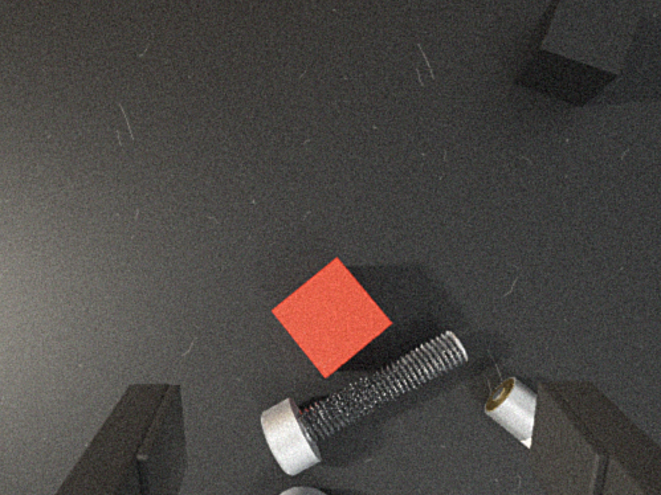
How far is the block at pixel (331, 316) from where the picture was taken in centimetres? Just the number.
27.7
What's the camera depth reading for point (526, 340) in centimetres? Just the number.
32
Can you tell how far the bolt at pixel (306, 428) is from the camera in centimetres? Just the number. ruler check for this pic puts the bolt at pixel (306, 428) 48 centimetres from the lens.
48
